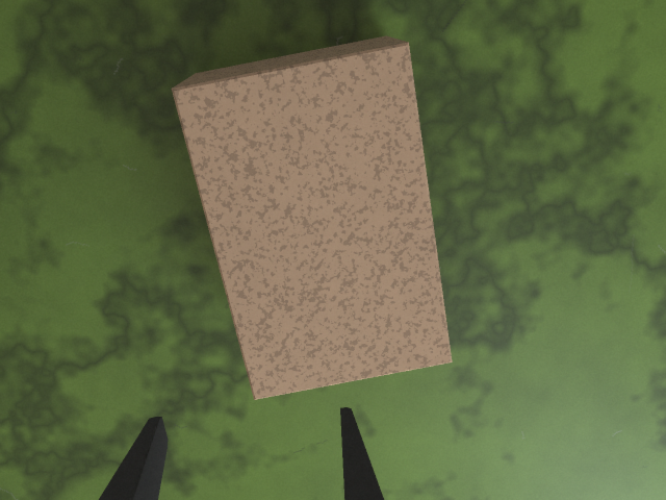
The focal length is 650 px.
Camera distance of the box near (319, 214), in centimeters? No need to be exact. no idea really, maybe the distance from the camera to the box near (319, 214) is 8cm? Approximately 23cm
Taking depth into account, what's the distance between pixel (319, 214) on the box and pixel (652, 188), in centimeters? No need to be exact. Approximately 16cm
